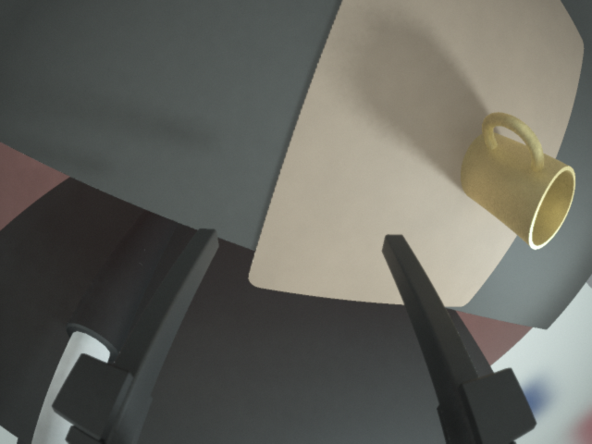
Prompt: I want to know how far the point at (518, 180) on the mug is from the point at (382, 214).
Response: 11.3cm

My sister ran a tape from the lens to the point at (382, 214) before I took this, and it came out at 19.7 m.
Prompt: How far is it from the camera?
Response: 19.7 m can't be right. It looks like about 19.7cm.

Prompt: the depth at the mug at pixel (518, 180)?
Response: 12.2cm

